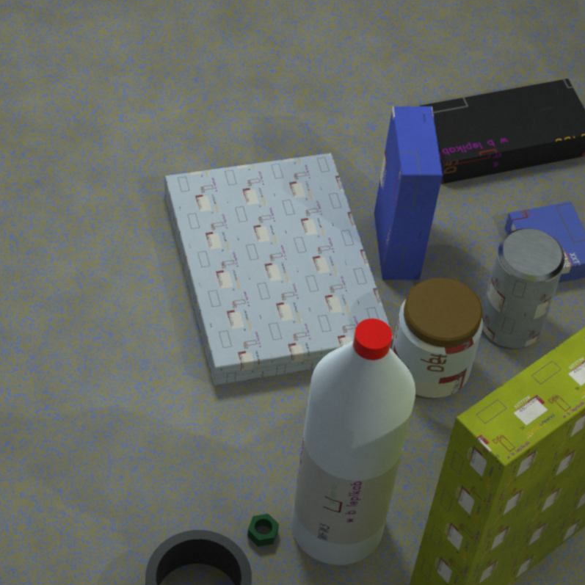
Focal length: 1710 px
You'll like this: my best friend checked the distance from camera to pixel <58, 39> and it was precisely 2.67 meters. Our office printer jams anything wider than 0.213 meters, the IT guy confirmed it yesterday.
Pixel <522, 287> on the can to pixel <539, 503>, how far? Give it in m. 0.37
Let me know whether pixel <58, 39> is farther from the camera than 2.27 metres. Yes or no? Yes.
